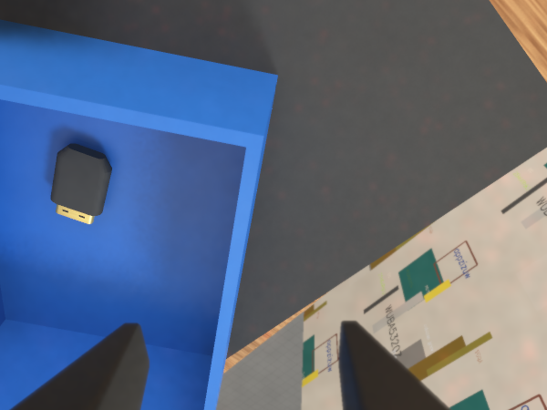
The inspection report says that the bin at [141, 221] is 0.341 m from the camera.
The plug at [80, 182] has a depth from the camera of 0.313 m.
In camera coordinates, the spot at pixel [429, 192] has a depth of 0.317 m.
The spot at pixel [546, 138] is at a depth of 0.293 m.
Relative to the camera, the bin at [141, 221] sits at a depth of 0.341 m.
